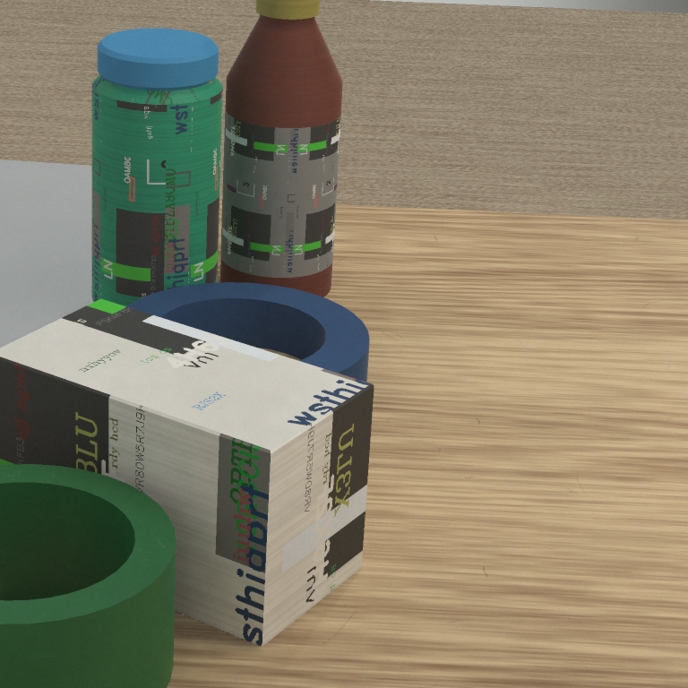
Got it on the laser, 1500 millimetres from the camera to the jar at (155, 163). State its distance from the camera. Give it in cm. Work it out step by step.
Distance from the camera = 150.0 cm (from the question)
So the depth is 150.0 cm.
